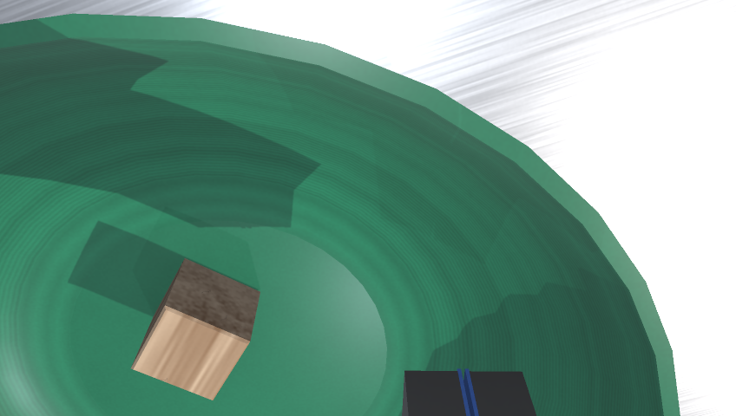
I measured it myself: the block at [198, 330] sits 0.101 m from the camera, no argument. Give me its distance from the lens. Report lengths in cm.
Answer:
10.1 cm
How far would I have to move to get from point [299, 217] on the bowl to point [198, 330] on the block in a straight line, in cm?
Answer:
2.4 cm
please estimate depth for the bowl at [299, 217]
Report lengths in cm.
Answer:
10.8 cm
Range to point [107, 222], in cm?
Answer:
10.7 cm
